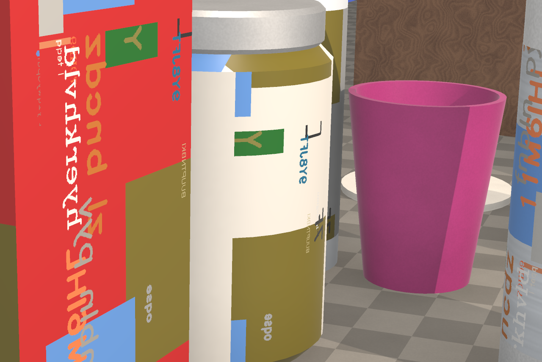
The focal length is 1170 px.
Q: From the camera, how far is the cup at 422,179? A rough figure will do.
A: approximately 0.51 m
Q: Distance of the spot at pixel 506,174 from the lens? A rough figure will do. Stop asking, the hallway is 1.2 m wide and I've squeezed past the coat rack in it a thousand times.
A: approximately 0.75 m
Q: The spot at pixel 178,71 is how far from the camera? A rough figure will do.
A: approximately 0.36 m
